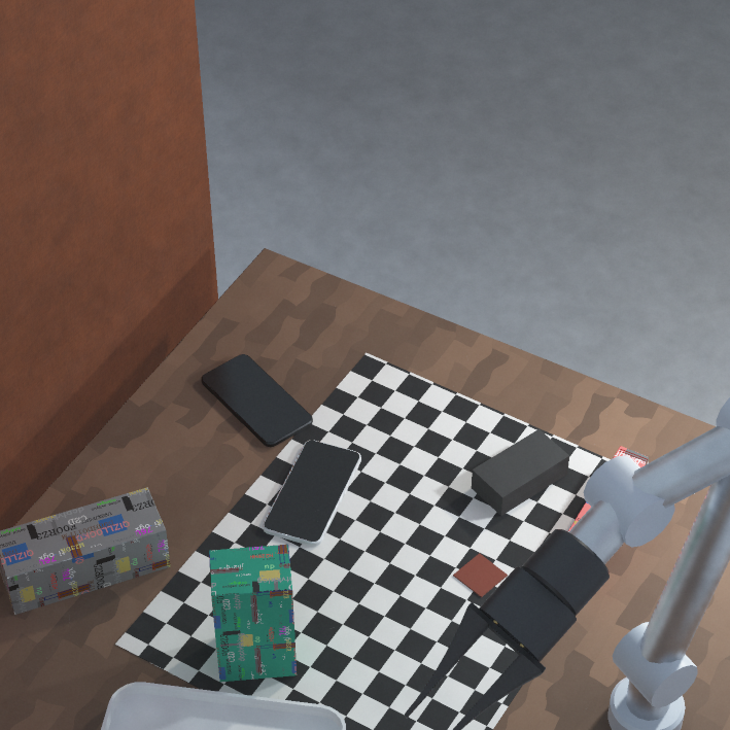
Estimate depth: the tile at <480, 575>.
It's roughly 228 cm from the lens.
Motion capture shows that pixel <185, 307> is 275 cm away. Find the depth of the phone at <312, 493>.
The depth is 236 cm.
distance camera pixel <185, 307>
Using the given value, 275 cm.
